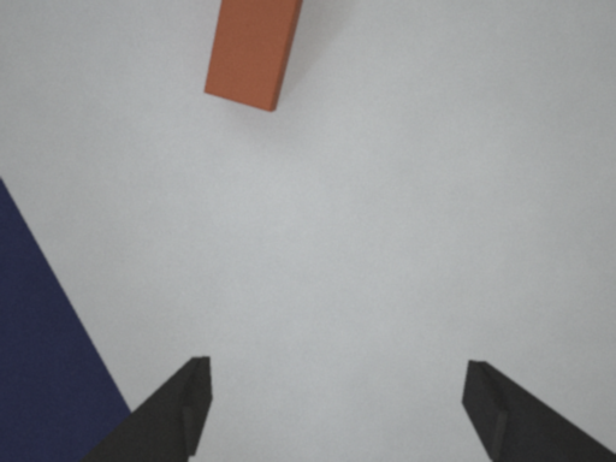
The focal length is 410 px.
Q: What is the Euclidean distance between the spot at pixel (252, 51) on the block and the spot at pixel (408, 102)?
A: 11.3 centimeters.
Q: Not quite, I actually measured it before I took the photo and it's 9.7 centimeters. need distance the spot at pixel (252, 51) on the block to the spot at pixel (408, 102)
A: 9.7 centimeters.
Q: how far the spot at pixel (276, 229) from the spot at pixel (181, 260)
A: 6.8 centimeters.
